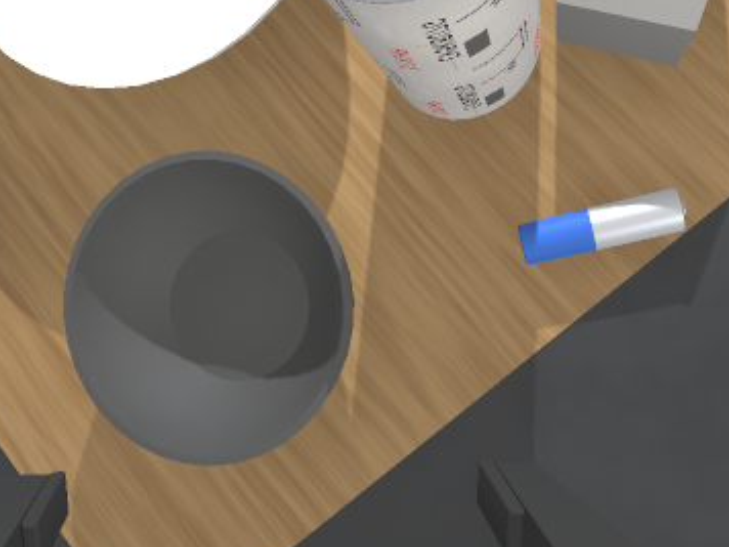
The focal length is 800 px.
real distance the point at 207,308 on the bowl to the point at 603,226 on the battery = 14.8cm
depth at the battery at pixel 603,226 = 27.2cm
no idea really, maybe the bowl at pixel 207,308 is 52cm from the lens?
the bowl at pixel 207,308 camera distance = 31.4cm
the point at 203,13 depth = 31.3cm
